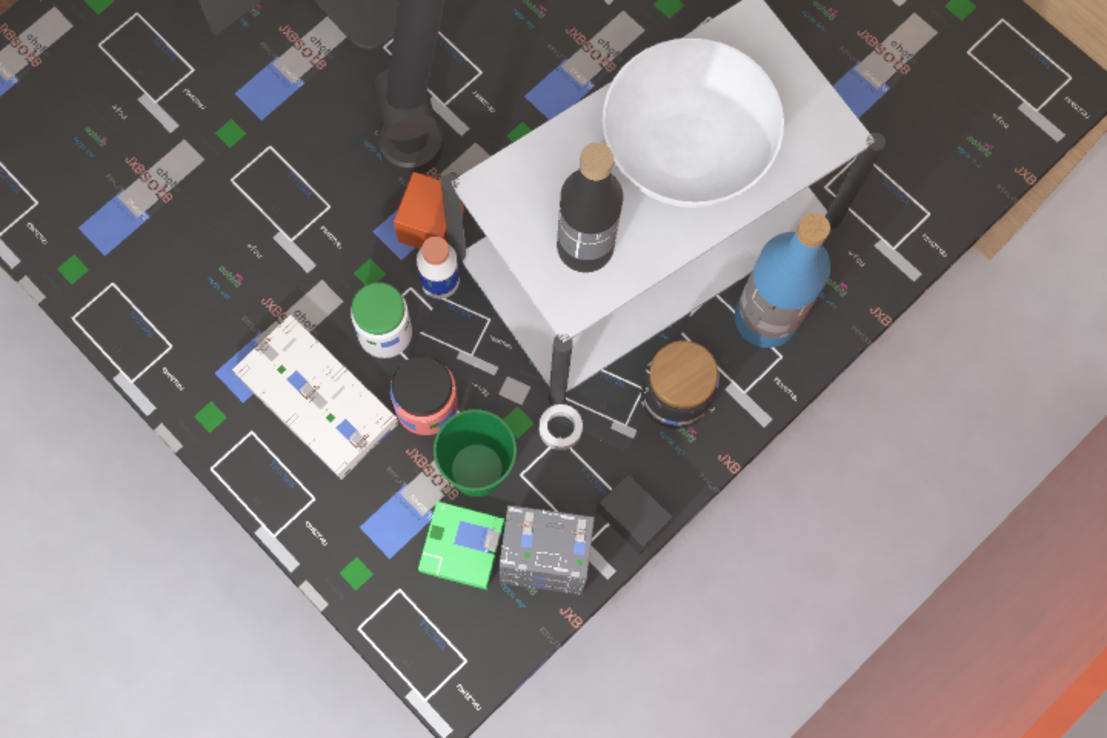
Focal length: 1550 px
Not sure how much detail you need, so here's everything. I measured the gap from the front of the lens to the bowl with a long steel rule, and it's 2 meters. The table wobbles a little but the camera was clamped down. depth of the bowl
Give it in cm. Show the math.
Depth ~ 200.0 cm (as stated)
No estimate is needed, so the answer is 200.0 cm.
